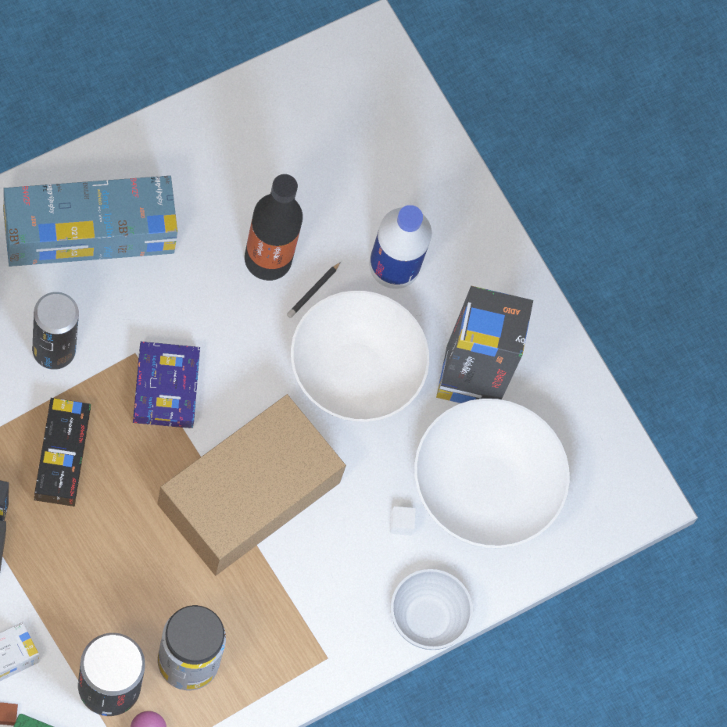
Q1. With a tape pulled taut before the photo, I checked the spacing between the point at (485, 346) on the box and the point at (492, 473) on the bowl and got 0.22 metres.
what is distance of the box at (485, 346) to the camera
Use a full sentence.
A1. The range from the camera to the box at (485, 346) is 3.65 metres.

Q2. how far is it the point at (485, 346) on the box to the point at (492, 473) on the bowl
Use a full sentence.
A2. From the point at (485, 346) on the box to the point at (492, 473) on the bowl it is 0.22 metres.

